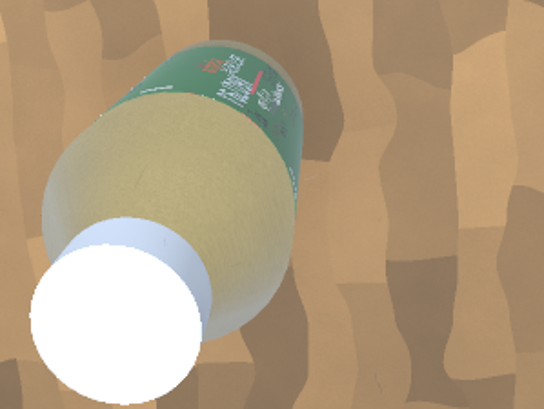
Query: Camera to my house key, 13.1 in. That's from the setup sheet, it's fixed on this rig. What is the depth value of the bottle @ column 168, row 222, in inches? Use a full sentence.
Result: Seen from the camera, the bottle @ column 168, row 222 lies at a depth of 6 in.
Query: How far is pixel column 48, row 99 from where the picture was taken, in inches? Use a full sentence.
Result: Measured from the camera, pixel column 48, row 99 is 11 in away.
